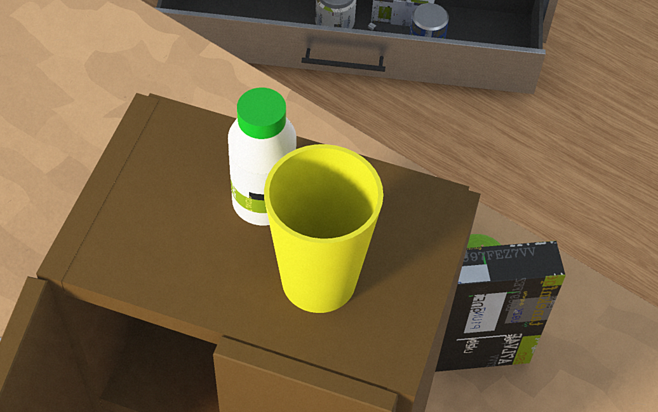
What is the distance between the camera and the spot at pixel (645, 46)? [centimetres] 246.5 cm
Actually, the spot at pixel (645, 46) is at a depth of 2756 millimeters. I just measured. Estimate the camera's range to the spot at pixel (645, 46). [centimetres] 275.6 cm
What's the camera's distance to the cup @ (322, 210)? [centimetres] 81.1 cm
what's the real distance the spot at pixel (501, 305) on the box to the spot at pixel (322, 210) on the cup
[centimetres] 40.2 cm
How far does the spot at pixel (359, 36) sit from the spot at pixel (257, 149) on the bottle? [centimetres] 178.9 cm
